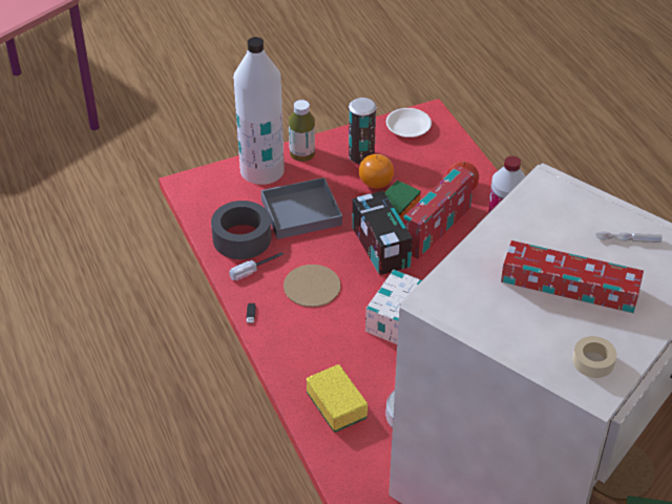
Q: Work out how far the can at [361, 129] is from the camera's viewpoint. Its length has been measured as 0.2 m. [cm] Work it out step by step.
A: True span: about 20.0 cm (given)
Edges: (362, 98), (362, 161)
Span in the image = 161 - 98 = 63 px
Focal length: about 1240 px
Distance = focal length * true span / span in the image = 1240 * 20.0 / 63 = 393.7 cm
